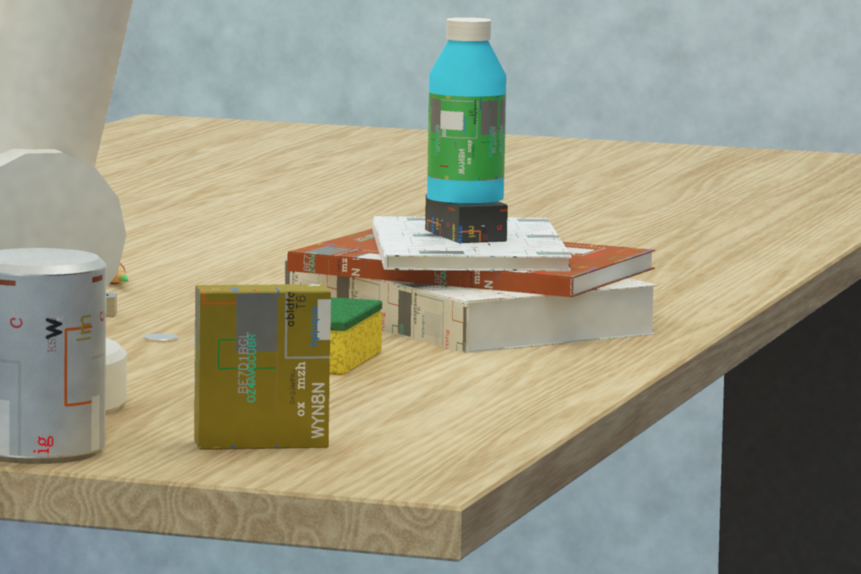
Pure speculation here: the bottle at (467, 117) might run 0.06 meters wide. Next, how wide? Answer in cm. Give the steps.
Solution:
Distance from the camera ≈ 256.2 cm
Opposite edges: (429, 109), (505, 111)
Size in the image = √((505 - 429)² + (111 - 109)²) = 76 px
Focal length ≈ 3820 px
Physical size = distance from the camera · size in the image / focal length = 256.2 · 76 / 3820 = 5.1 cm
